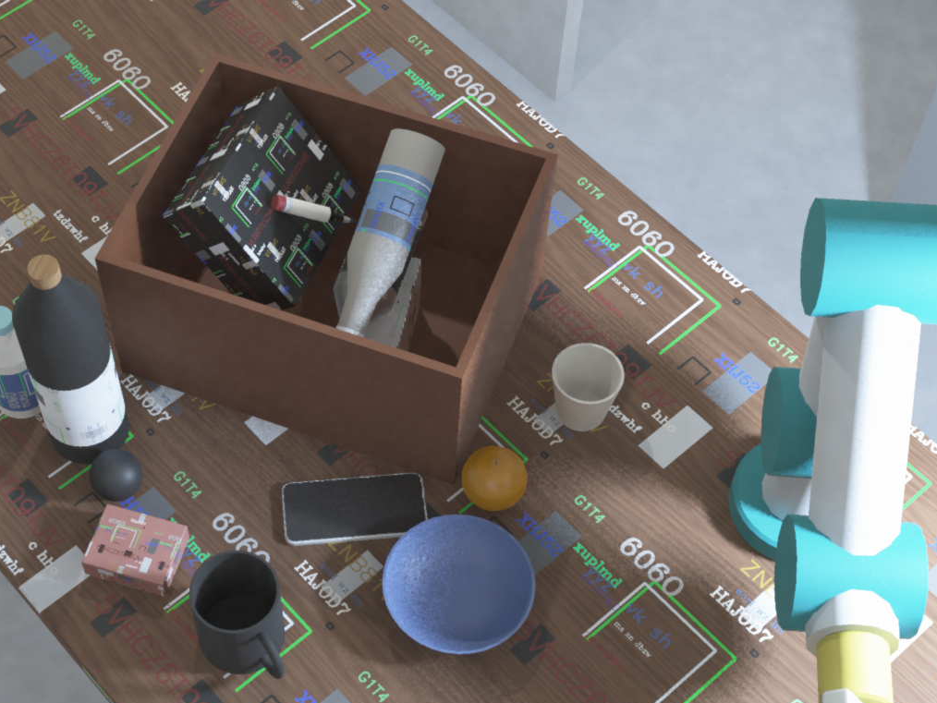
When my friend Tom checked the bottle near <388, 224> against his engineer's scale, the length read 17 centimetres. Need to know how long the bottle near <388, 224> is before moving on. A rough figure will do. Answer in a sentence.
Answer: You said it's 17 centimetres.
